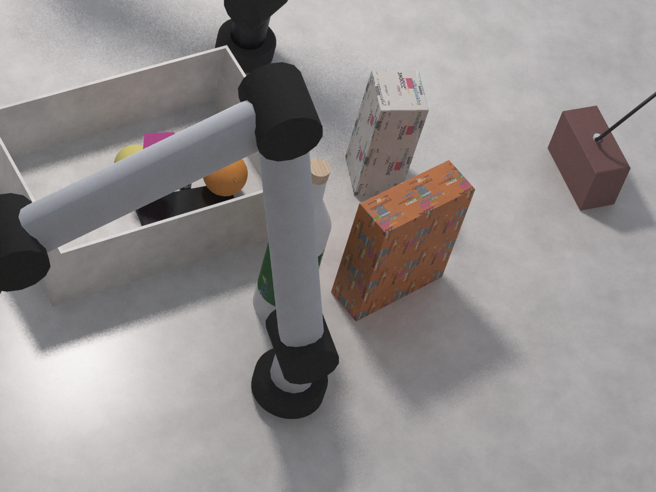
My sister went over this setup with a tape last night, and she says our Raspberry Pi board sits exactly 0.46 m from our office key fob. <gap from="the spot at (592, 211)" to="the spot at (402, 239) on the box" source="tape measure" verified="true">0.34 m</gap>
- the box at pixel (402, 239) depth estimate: 2.47 m.
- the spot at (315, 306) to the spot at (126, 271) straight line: 0.27 m.
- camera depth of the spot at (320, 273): 2.59 m.
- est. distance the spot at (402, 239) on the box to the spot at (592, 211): 0.34 m.
